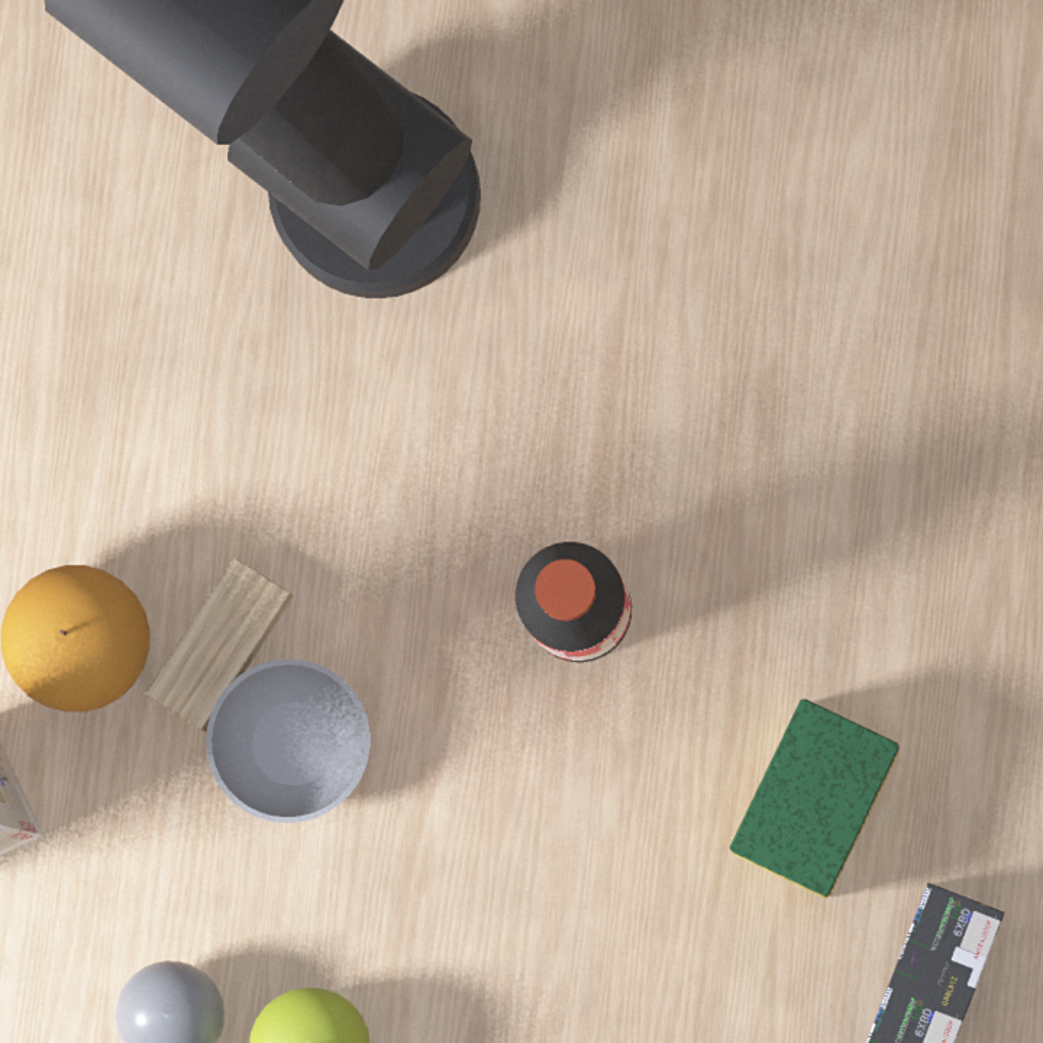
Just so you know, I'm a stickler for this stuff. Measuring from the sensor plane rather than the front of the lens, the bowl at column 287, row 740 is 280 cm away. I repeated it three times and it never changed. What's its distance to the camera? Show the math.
Depth: about 280.0 cm (from the question)
No estimate is needed, so the answer is 280.0 cm.
